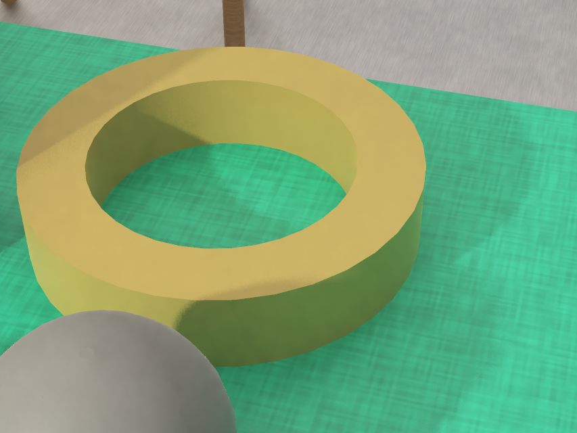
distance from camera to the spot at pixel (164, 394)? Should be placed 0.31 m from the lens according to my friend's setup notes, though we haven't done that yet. That's 0.229 m.
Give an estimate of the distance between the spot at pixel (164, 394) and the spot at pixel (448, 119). About 0.185 m apart.
